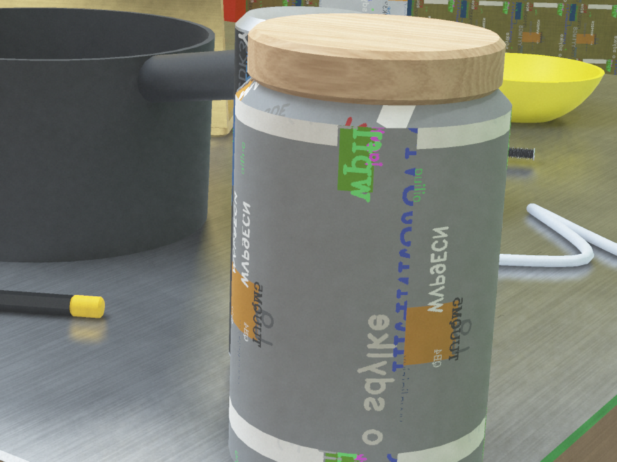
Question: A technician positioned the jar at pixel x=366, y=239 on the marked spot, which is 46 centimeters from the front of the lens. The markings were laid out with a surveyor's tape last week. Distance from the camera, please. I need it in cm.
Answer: The jar at pixel x=366, y=239 is at a depth of 46 centimeters.

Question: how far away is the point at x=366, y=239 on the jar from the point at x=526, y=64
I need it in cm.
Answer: The direct distance between the point at x=366, y=239 on the jar and the point at x=526, y=64 works out to 84.4 centimeters.

